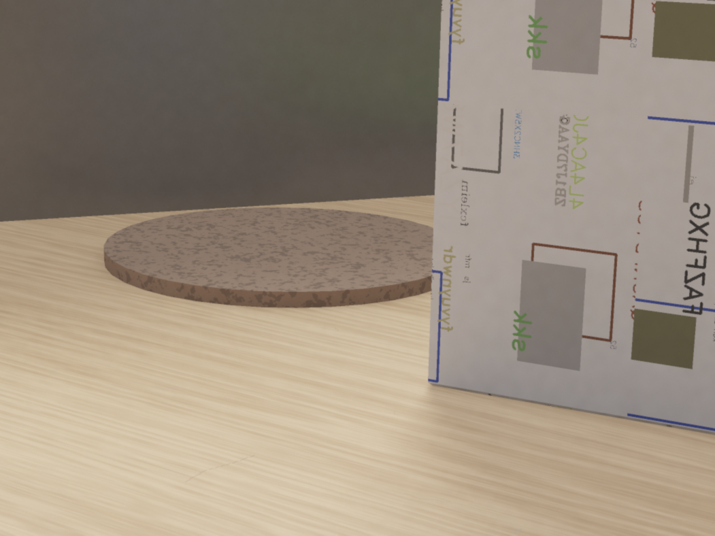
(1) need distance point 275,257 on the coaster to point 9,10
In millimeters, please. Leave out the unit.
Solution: 112
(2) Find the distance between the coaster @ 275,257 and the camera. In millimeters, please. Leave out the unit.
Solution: 415
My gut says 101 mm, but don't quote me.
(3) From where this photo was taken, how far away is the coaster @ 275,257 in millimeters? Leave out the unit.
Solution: 415
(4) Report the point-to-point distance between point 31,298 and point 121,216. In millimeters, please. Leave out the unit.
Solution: 94
